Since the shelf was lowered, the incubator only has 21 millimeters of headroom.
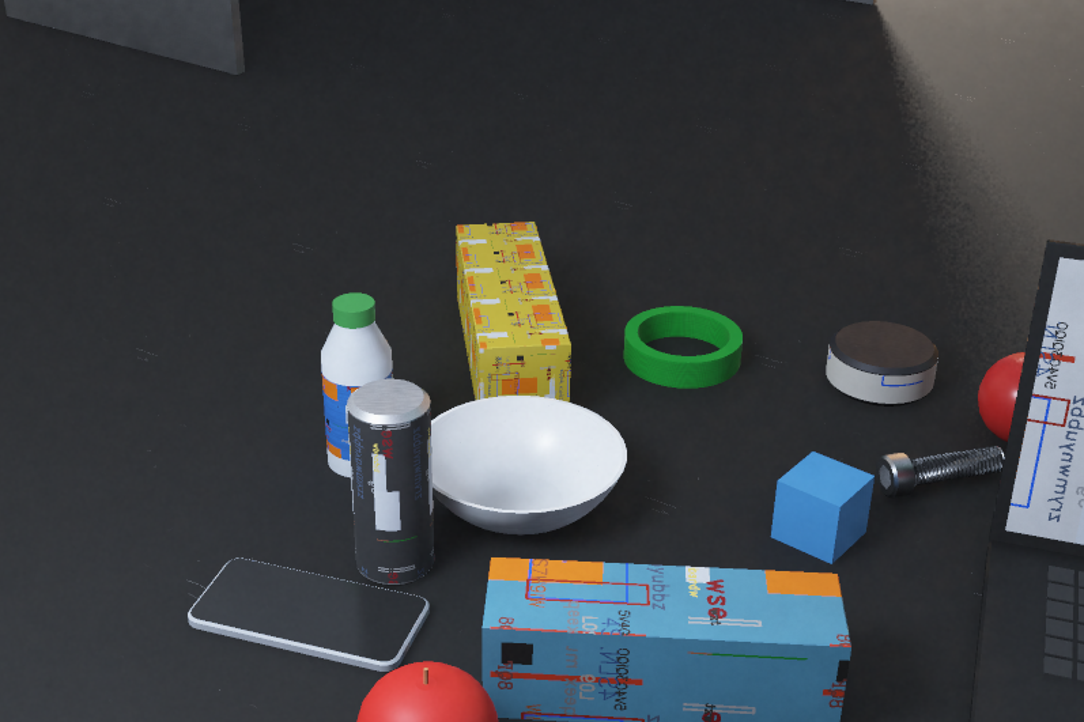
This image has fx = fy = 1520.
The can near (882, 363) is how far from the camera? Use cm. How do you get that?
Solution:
Real size ≈ 8.2 cm
Edges: (829, 356), (935, 371)
Apparent size = √((935 - 829)² + (371 - 356)²) = 107 px
Depth = focal length · real size / apparent size = 1520 · 8.2 / 107 = 116.5 cm
